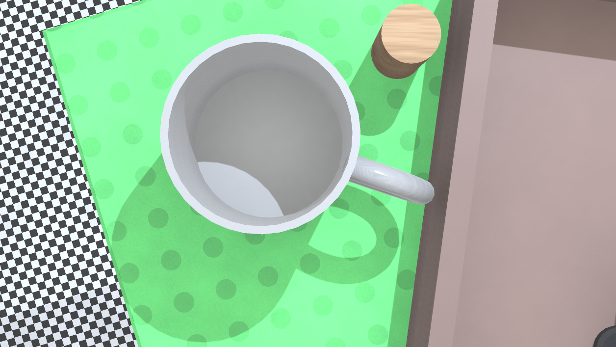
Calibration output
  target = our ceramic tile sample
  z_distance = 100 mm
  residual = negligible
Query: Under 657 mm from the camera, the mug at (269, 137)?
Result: Yep.
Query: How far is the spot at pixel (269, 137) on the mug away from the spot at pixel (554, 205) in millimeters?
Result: 137 mm.
